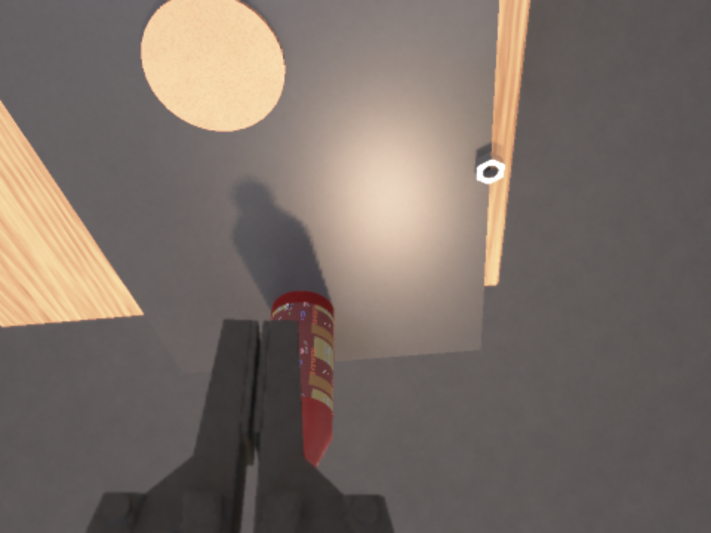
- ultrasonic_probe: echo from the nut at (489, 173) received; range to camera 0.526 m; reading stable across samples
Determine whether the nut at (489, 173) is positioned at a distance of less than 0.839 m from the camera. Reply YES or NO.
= YES
